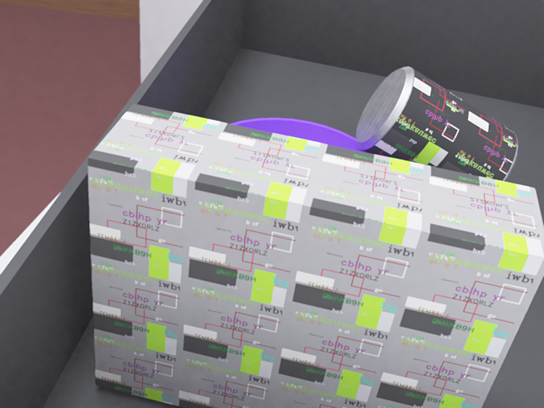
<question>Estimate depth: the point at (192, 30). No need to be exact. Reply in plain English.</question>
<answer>Relative to the camera, the point at (192, 30) sits at a depth of 56 centimeters.</answer>
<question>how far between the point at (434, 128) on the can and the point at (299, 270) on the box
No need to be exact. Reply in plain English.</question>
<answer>Between the point at (434, 128) on the can and the point at (299, 270) on the box, the distance is 22 centimeters.</answer>
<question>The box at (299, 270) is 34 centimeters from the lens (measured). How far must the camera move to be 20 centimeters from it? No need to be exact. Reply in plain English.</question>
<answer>That would be 14 centimeters.</answer>
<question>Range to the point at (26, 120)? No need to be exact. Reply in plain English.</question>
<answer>The distance from the camera to the point at (26, 120) is 224 centimeters.</answer>
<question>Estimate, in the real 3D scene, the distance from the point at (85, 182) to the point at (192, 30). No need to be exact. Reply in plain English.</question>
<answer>The 3D distance between the point at (85, 182) and the point at (192, 30) comes to 21 centimeters.</answer>
